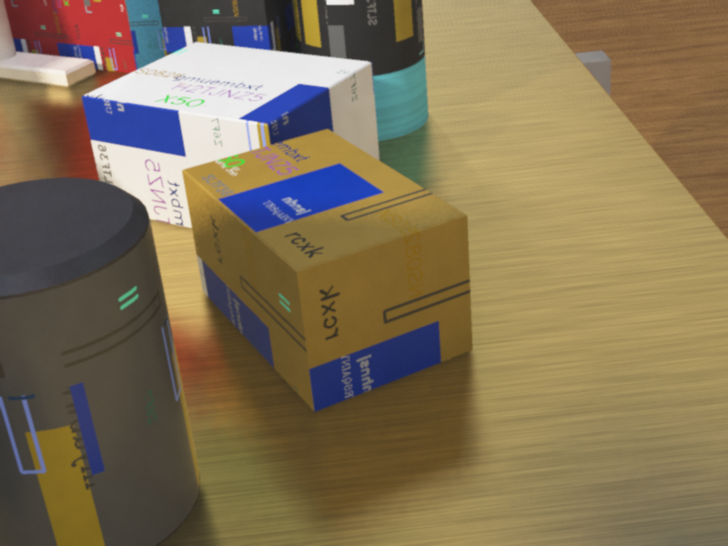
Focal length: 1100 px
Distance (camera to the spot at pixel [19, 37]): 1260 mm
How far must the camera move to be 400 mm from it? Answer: 860 mm
